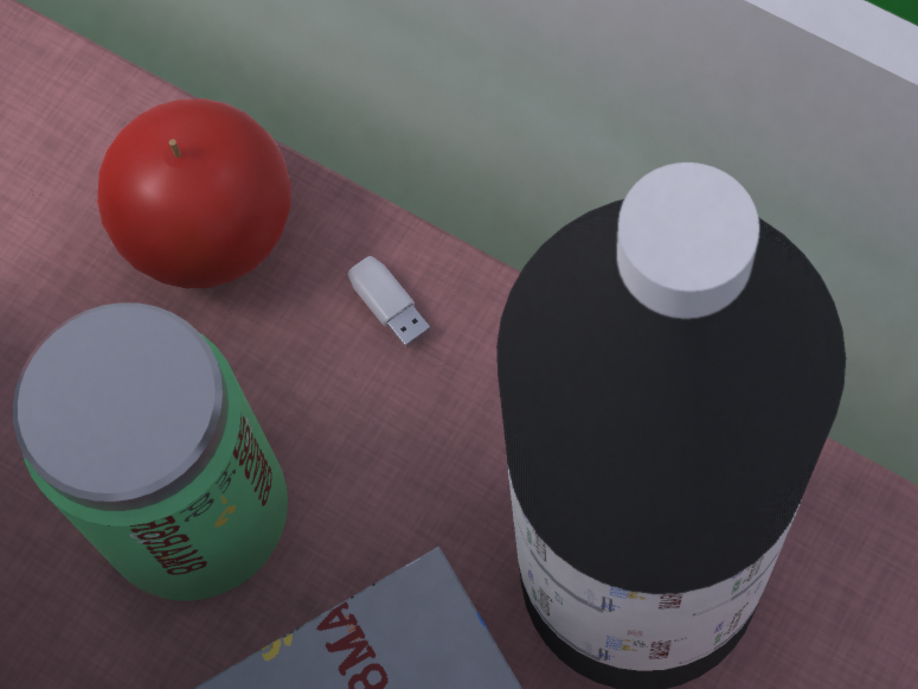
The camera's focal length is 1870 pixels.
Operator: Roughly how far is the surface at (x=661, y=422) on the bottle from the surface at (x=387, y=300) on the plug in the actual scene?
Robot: about 299 mm
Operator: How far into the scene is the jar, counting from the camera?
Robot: about 567 mm
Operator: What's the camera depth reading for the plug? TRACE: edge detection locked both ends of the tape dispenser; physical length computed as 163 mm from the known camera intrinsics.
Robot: about 717 mm
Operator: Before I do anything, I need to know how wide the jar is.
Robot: about 67 mm
